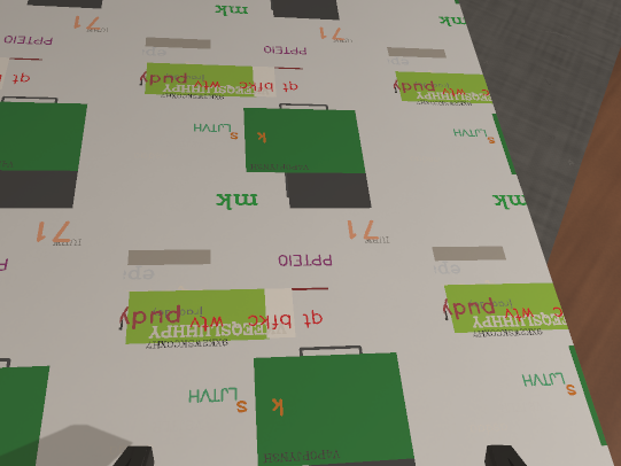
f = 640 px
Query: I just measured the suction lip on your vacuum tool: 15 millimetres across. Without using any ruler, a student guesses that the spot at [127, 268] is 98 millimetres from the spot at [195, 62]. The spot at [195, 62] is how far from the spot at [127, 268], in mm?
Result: 91 millimetres
